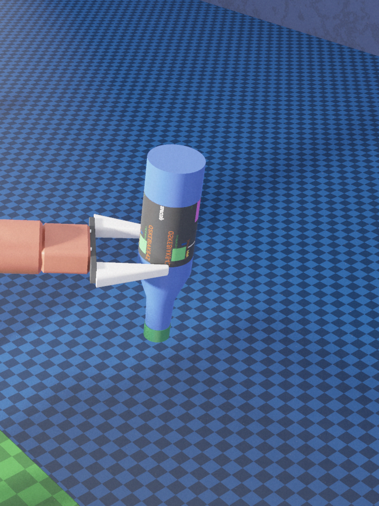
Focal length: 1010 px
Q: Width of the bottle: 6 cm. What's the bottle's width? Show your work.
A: True span = 6.0 cm (from the question)
Answer: 6.0 cm
